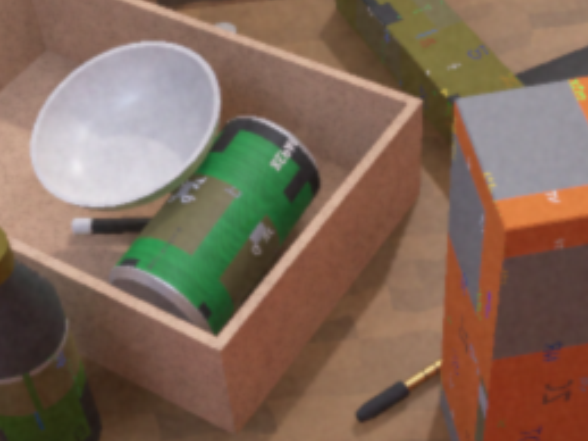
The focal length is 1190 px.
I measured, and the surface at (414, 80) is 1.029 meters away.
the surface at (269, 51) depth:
0.951 meters.
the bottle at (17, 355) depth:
0.713 meters.
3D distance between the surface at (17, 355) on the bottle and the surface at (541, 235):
0.327 meters.
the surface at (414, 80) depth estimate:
1.029 meters.
